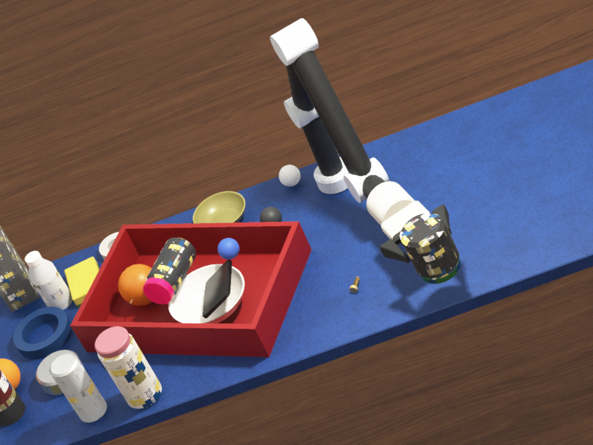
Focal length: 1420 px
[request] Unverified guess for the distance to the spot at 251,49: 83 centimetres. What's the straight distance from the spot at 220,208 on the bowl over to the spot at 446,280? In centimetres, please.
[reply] 61 centimetres
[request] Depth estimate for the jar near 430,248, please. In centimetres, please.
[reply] 232 centimetres
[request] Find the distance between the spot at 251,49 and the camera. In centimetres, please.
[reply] 459 centimetres
